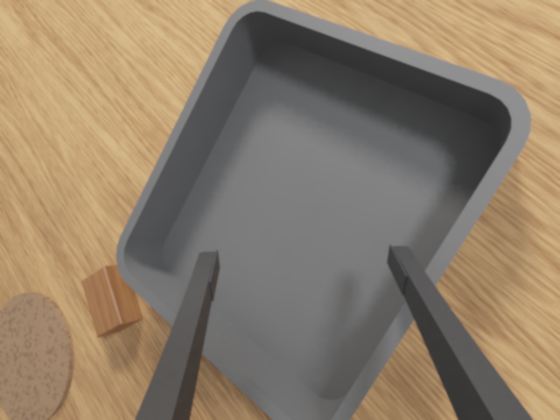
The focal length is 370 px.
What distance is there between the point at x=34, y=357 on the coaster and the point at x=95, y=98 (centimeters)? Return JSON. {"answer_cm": 19.8}
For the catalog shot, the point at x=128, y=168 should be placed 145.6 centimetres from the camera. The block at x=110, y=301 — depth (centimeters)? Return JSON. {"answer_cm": 22.6}
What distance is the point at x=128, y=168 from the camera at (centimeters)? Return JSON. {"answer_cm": 25.5}
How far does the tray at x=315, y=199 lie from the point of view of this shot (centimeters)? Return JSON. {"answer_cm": 19.3}
